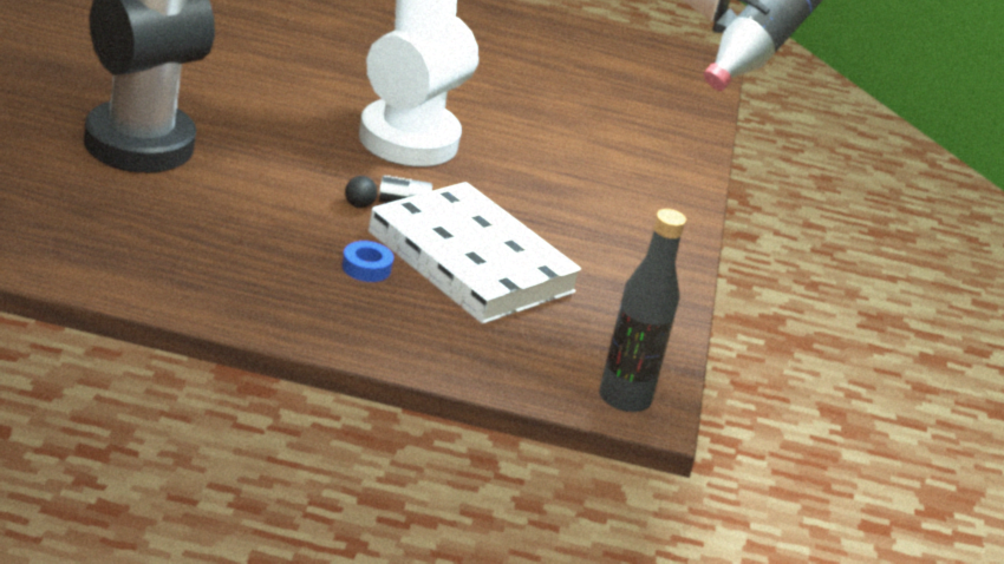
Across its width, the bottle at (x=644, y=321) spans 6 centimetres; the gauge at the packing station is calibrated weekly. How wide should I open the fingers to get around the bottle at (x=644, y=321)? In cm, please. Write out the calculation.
Actual size = 6.0 cm, as given
No estimate is needed, so the answer is 6.0 cm.
